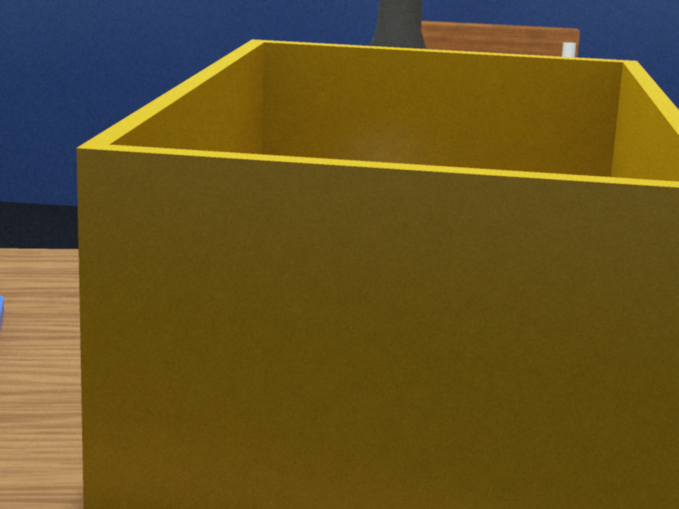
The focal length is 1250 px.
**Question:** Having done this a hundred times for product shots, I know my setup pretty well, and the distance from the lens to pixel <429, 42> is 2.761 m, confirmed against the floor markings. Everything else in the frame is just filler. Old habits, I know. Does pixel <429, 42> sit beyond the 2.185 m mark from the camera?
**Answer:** yes

